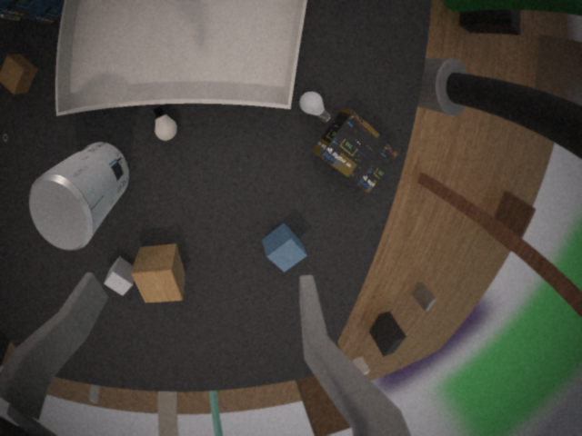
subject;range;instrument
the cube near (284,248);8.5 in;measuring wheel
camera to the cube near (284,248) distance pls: 8.5 in
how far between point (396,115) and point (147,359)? 18.9 in
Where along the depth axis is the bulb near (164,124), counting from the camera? 5.8 in
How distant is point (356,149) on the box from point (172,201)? 6.4 in
